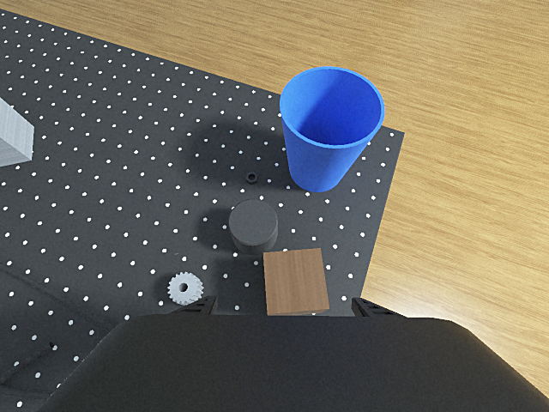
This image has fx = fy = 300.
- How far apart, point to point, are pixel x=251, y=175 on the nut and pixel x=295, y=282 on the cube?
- About 5.7 in
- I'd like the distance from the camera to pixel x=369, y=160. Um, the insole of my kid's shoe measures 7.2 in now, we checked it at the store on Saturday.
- About 14.1 in
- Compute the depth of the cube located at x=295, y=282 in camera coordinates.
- About 9.8 in
